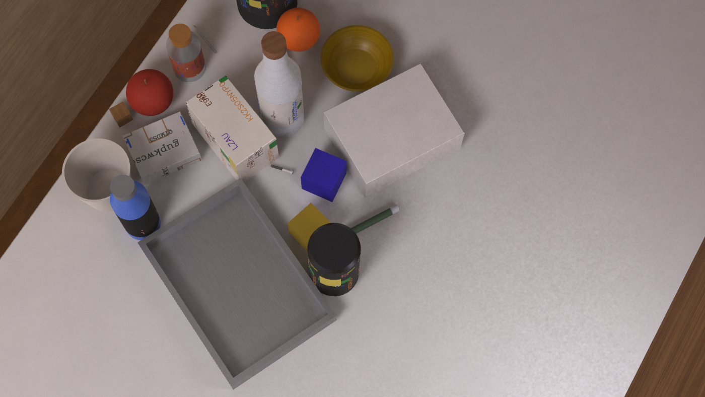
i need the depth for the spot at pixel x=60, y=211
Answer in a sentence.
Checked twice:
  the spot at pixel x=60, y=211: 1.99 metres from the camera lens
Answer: Seen from the camera, the spot at pixel x=60, y=211 lies at a depth of 1.99 metres.
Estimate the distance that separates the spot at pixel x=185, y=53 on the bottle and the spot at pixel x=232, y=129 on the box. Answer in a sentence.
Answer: Going straight from the spot at pixel x=185, y=53 on the bottle to the spot at pixel x=232, y=129 on the box covers 0.17 metres.
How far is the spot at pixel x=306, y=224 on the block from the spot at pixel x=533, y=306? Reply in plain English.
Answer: Straight-line distance, the spot at pixel x=306, y=224 on the block to the spot at pixel x=533, y=306: 0.43 metres.
